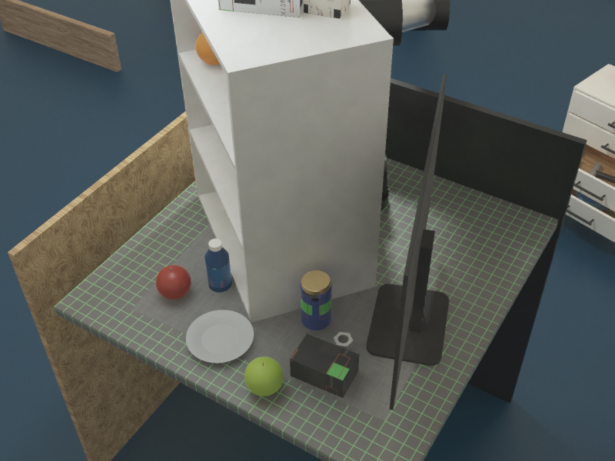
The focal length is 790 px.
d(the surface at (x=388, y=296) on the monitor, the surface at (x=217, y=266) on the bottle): 0.41 meters.
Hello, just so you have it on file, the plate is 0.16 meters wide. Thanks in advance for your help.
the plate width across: 0.16 meters.
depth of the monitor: 1.97 meters.
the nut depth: 1.88 meters.
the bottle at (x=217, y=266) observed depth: 1.94 meters.
